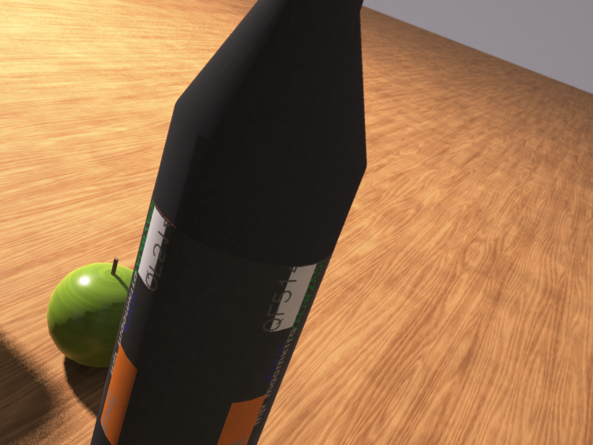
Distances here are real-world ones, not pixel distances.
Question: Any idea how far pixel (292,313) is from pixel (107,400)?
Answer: About 9.5 centimeters

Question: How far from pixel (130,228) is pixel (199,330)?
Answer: About 30.9 centimeters

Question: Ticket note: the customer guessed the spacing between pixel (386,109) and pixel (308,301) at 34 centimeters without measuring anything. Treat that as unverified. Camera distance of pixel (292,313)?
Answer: About 23.7 centimeters

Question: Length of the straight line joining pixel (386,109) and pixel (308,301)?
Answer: About 112.9 centimeters

